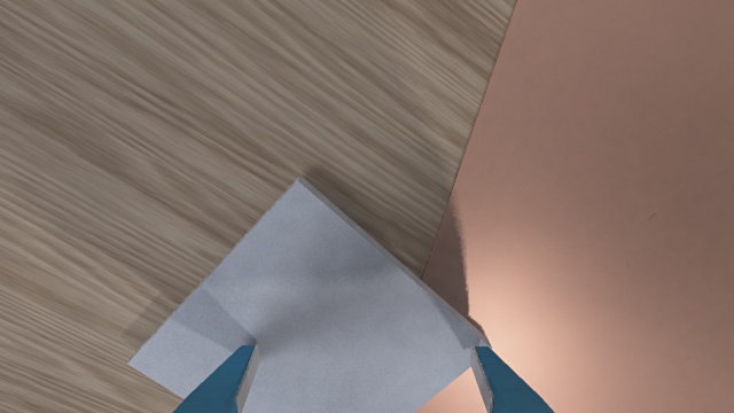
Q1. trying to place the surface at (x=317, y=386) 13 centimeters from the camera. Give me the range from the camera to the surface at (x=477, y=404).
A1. Its depth is about 19 centimeters.

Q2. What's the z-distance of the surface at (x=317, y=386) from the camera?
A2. Somewhere near 17 centimeters.

